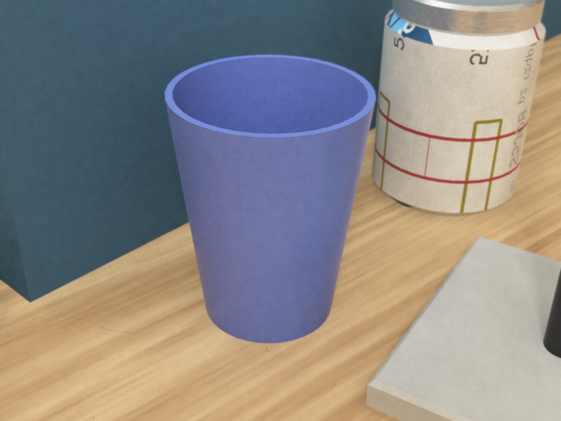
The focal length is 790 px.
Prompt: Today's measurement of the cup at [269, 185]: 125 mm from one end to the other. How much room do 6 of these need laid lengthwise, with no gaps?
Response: That comes to 750 mm.

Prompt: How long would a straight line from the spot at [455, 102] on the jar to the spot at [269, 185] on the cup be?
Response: Straight line: 148 mm.

